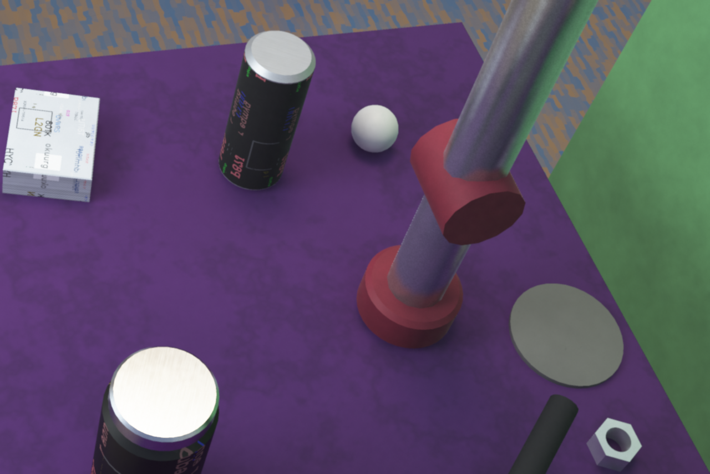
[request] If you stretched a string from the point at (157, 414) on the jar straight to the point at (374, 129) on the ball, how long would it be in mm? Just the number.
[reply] 397
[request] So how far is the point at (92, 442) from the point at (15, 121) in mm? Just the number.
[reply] 264
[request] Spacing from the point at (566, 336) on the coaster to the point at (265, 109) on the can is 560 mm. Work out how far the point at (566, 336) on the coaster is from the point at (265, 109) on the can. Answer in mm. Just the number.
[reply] 560
